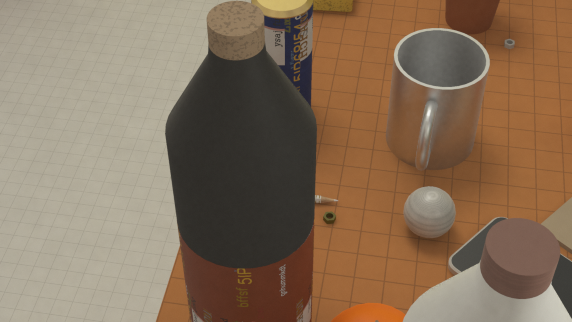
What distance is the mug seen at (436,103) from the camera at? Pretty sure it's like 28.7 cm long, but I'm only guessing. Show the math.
Actual span ≈ 12.5 cm
Edges: (430, 169), (444, 28)
Span in pixels = √((444 - 430)² + (169 - 28)²) = 142 px
Focal length ≈ 940 px
Depth = focal length · actual span / span in pixels = 940 · 12.5 / 142 = 82.7 cm
